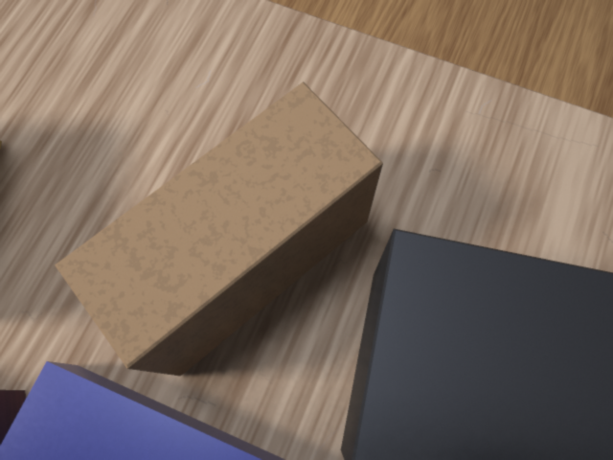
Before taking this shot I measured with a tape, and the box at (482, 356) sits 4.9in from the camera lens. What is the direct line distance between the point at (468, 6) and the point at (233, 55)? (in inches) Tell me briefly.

Straight line: 37.6in.

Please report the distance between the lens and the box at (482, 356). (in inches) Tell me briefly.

The depth is 4.9in.

